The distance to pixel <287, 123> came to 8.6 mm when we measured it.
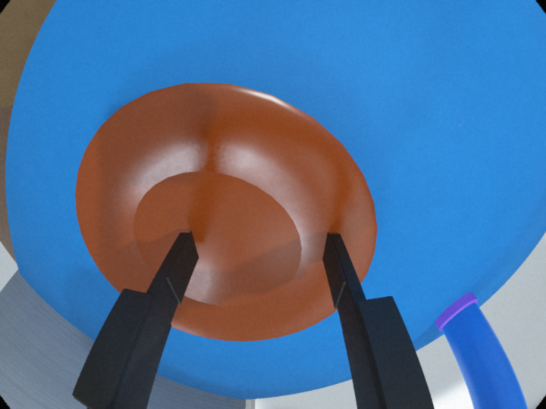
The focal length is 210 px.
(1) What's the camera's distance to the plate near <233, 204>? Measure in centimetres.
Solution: 12 centimeters
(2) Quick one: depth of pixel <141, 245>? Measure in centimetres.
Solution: 13.5 centimeters
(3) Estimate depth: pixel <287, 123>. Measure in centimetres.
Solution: That 8.6 mm doesn't fit this picture. I'd estimate 8.6 centimeters.
